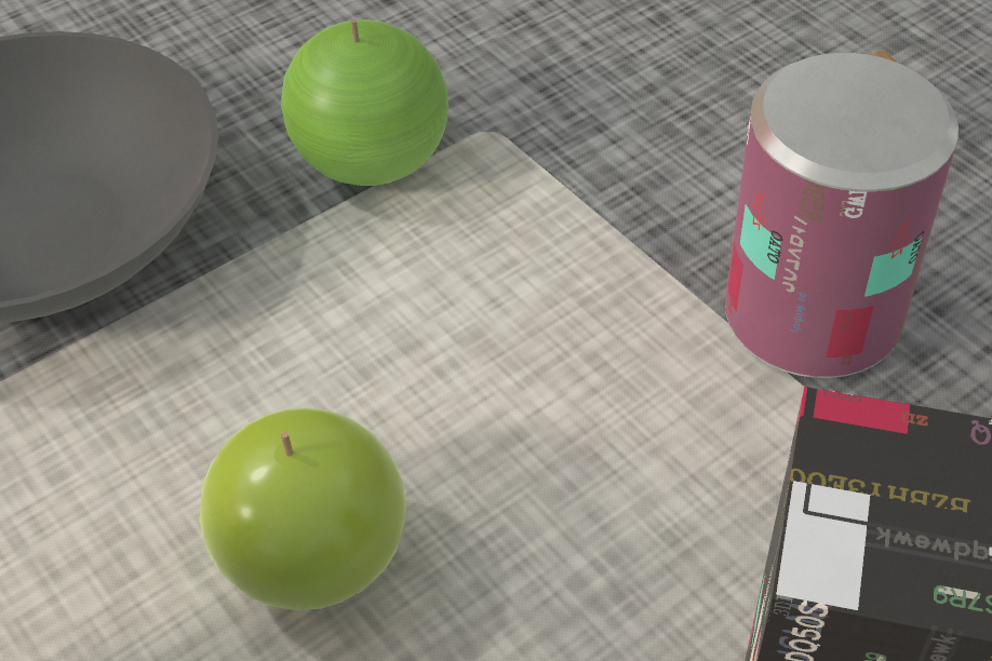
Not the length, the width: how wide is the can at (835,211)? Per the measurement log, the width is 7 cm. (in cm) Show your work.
Actual span = 7.0 cm (given)
So the width is 7.0 cm.
